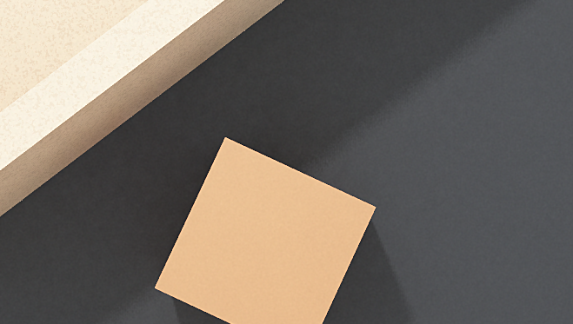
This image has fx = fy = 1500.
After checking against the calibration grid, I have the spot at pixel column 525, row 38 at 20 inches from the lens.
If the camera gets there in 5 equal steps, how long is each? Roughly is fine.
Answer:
4 inches.
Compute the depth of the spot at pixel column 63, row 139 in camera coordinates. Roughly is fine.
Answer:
Approx. 18 inches.
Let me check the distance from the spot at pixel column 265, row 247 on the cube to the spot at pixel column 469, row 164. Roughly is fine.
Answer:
Approx. 4 inches.
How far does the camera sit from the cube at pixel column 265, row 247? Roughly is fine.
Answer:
Approx. 18 inches.
